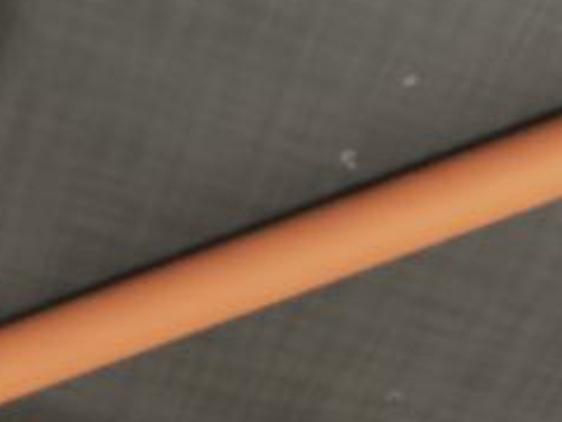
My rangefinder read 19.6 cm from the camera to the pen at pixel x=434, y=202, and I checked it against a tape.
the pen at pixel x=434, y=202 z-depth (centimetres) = 19.6
